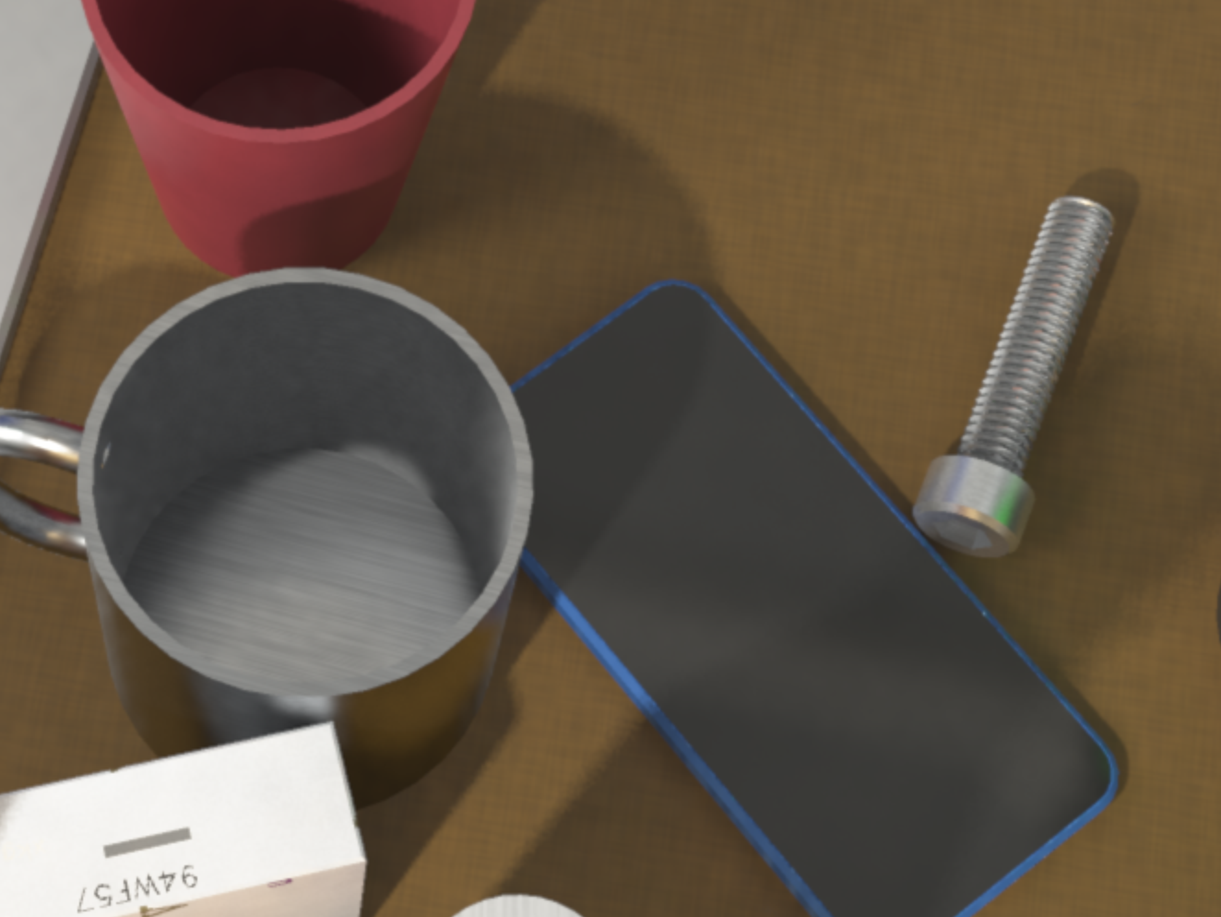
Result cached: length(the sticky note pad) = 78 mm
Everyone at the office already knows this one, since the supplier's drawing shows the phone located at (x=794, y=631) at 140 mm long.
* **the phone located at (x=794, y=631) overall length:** 140 mm
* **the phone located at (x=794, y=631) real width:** 68 mm
